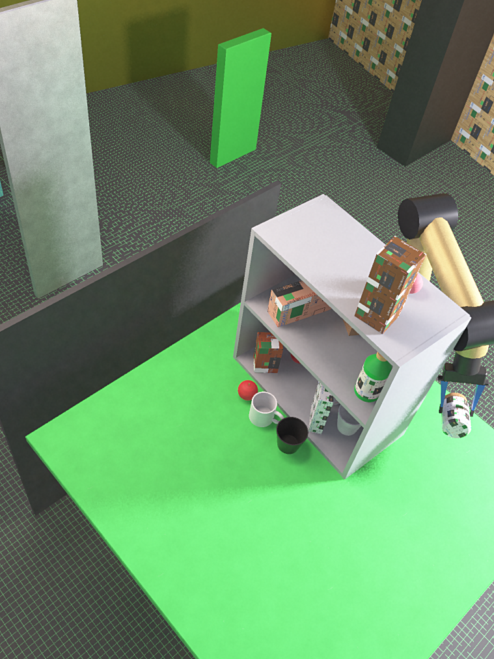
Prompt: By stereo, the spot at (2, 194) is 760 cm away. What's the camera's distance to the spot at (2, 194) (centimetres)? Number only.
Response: 760

